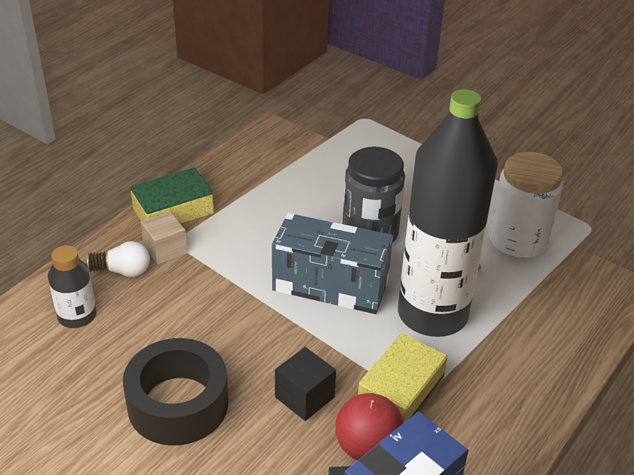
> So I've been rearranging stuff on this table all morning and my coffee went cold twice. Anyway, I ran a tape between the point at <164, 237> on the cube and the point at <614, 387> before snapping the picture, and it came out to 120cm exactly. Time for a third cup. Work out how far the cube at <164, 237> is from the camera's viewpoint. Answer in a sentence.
The distance from the camera to the cube at <164, 237> is 111.5cm.
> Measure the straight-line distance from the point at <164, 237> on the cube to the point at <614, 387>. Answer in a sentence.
The distance from the point at <164, 237> on the cube to the point at <614, 387> is 120cm.
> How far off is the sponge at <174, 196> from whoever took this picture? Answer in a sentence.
The distance from the camera to the sponge at <174, 196> is 117.7cm.
